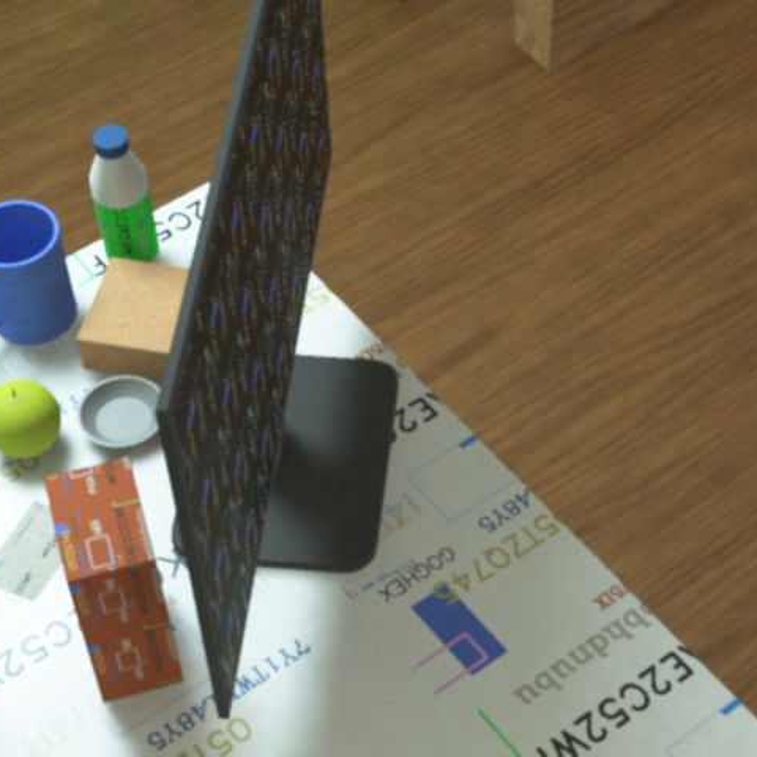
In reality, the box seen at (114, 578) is 0.06 metres wide.
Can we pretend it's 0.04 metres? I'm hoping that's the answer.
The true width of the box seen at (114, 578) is 0.06 metres.
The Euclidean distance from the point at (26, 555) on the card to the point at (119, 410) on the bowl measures 0.16 metres.
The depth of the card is 1.48 metres.
